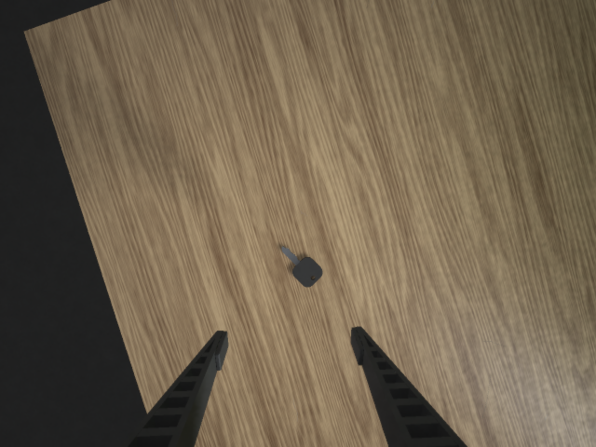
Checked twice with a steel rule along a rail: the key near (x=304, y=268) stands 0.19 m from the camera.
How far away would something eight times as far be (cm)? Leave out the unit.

152

